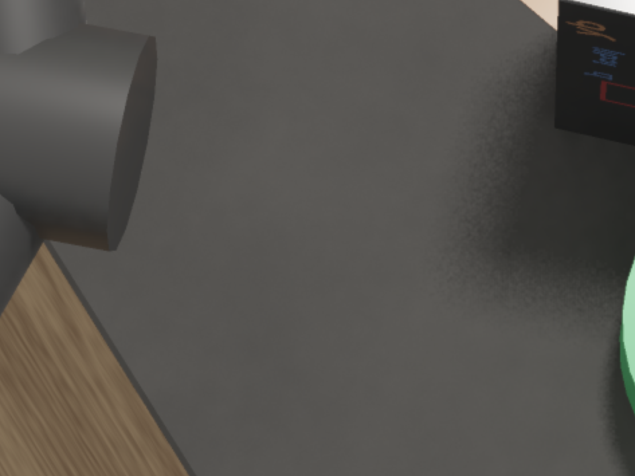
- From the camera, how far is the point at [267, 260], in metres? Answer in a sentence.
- Along the camera's viewing axis, the point at [267, 260] is 1.408 m out.
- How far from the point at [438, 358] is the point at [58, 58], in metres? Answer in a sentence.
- A straight line from the point at [58, 58] to the point at [438, 358] would be 0.252 m long.
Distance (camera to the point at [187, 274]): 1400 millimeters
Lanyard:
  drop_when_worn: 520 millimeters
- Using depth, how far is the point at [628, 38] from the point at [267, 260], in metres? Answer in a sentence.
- The 3D distance between the point at [628, 38] and the point at [267, 260] comes to 0.193 m.
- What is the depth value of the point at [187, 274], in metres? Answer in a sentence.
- The camera is separated from the point at [187, 274] by 1.4 m.
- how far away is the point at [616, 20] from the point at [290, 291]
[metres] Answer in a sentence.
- In the real scene, the point at [290, 291] and the point at [616, 20] are separated by 0.204 m, point to point.
